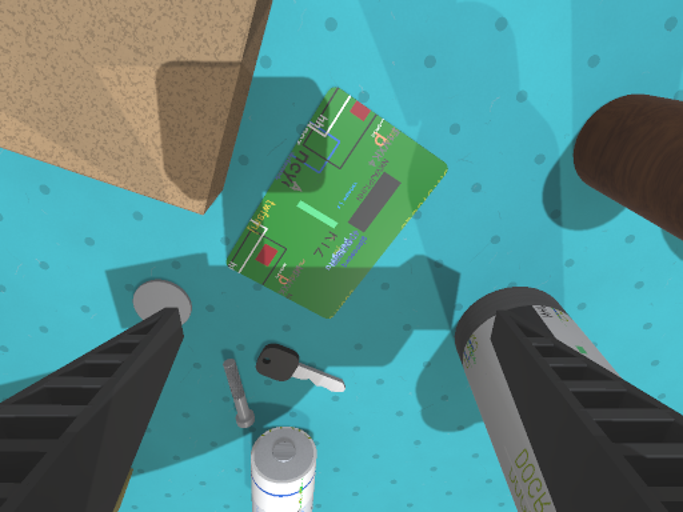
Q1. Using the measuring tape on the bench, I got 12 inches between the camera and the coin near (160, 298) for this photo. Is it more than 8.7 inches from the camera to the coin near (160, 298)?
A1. yes

